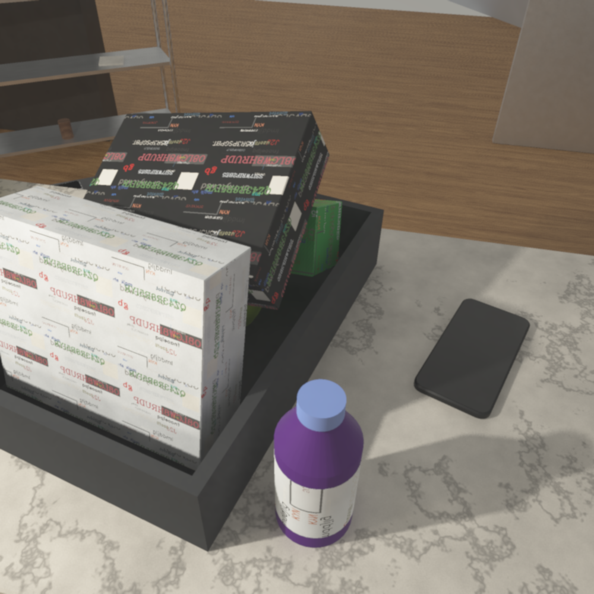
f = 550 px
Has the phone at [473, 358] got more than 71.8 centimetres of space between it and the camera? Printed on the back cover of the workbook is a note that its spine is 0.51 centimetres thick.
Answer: No
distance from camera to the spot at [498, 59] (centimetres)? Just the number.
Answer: 343.8
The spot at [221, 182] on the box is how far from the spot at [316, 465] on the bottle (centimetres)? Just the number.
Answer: 25.8
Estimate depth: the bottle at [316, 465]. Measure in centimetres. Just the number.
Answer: 33.8
